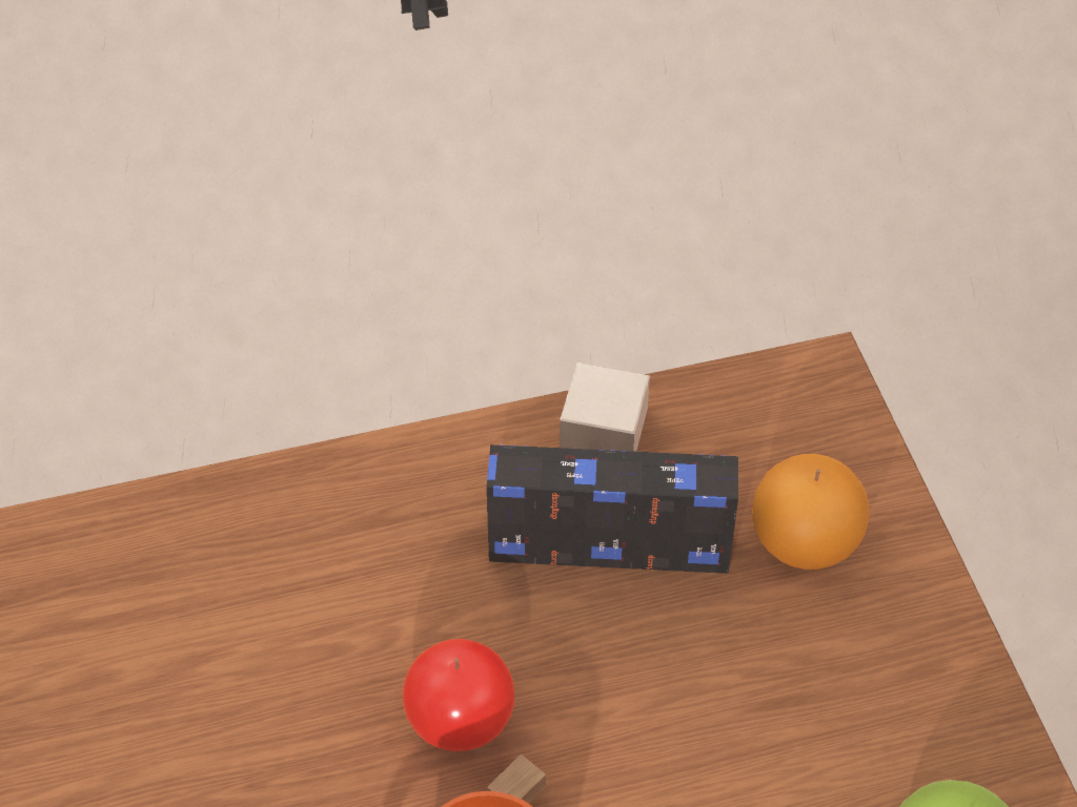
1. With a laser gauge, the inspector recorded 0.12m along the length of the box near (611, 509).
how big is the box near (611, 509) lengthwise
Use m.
0.12m
